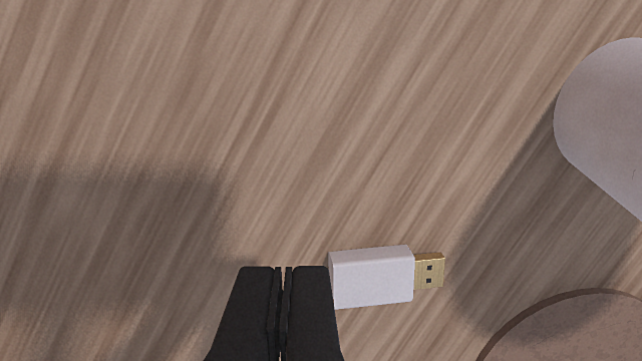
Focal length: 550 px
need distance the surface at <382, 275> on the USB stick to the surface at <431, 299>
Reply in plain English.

A straight line from the surface at <382, 275> on the USB stick to the surface at <431, 299> would be 3.1 cm long.

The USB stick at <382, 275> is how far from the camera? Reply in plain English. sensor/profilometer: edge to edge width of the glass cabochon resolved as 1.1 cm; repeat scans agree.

The USB stick at <382, 275> sits 18.8 cm from the camera.

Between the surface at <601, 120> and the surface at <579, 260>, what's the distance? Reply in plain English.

The surface at <601, 120> and the surface at <579, 260> are 7.4 cm apart.

